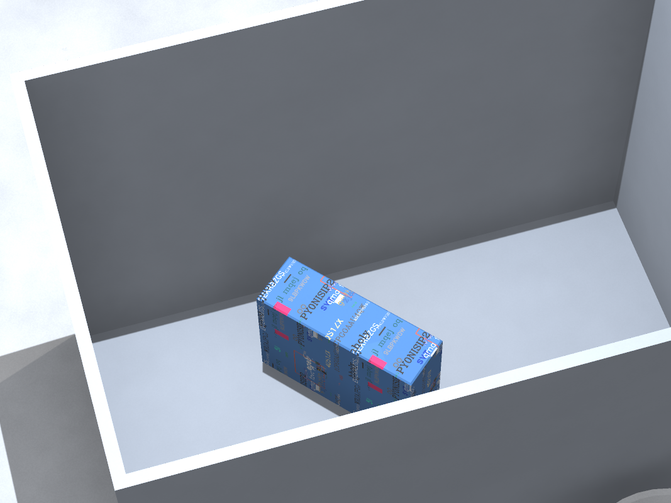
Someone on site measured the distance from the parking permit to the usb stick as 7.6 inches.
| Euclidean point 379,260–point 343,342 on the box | 4 inches |
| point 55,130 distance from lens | 32 inches |
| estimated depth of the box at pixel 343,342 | 35 inches |
